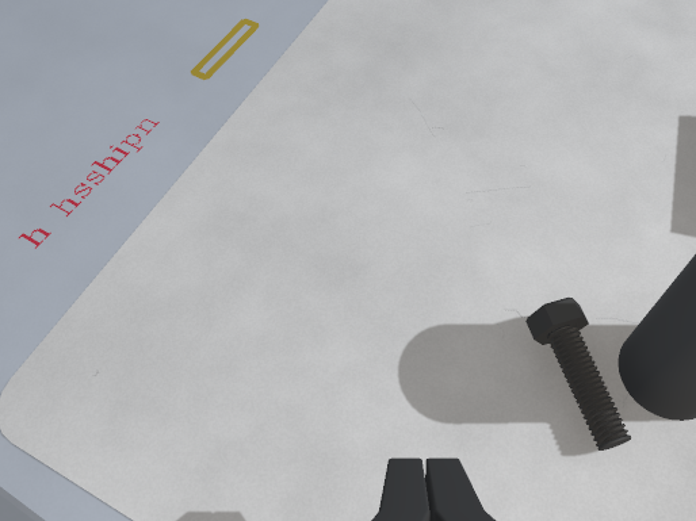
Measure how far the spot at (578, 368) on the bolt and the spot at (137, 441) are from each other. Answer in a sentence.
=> In the real scene, the spot at (578, 368) on the bolt and the spot at (137, 441) are separated by 13.1 centimeters, point to point.
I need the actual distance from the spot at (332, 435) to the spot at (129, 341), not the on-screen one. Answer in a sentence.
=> The straight-line distance between the spot at (332, 435) and the spot at (129, 341) is 7.3 centimeters.
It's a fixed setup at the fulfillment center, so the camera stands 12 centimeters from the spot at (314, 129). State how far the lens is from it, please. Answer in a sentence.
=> The range from the camera to the spot at (314, 129) is 12 centimeters.
